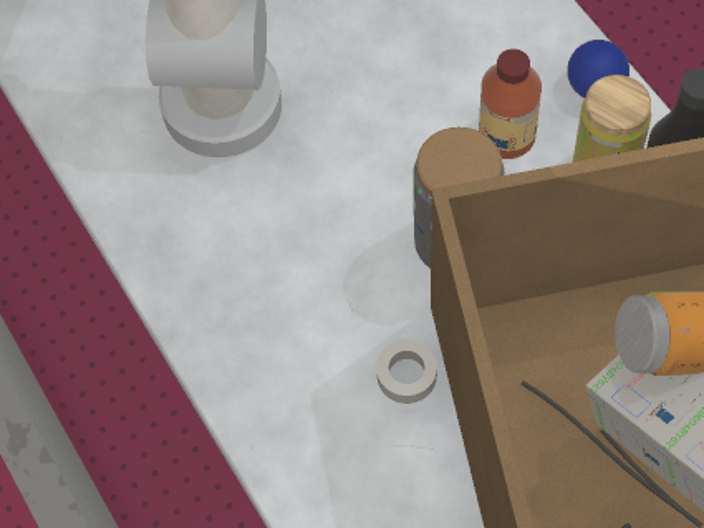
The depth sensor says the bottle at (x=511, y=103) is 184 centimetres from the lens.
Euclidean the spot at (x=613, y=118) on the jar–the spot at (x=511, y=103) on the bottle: 13.4 centimetres.
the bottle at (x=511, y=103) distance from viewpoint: 184 centimetres.
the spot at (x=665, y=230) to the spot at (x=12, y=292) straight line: 157.6 centimetres.
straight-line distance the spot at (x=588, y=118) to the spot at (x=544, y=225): 18.3 centimetres.
